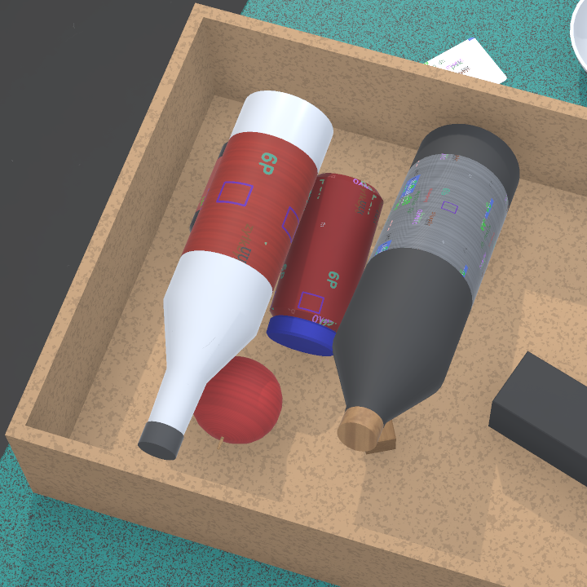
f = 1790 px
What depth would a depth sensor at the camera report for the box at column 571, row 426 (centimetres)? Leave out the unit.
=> 137
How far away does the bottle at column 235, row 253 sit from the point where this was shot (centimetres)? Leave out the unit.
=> 135
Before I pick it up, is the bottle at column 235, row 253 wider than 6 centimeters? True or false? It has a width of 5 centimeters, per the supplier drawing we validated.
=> false
